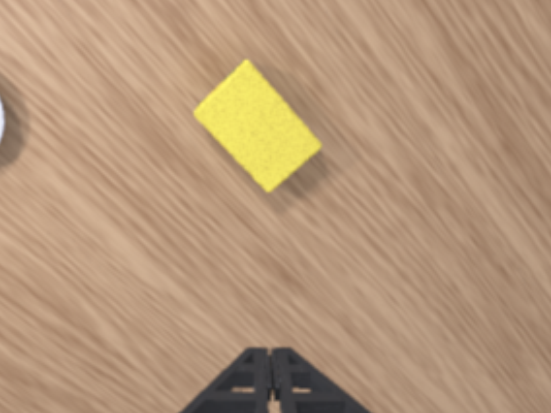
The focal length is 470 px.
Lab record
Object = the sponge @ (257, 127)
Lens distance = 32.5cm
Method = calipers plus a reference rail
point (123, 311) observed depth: 39.4cm
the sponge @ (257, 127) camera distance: 32.5cm
